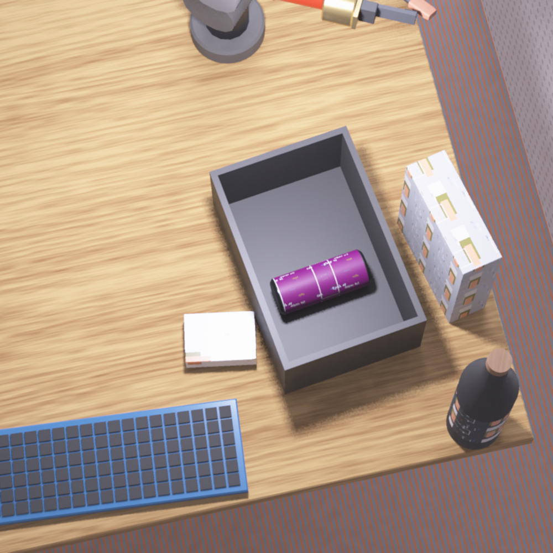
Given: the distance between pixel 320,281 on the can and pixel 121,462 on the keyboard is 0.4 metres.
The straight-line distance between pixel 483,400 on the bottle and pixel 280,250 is 0.5 metres.
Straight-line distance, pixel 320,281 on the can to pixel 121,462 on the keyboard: 0.4 metres.
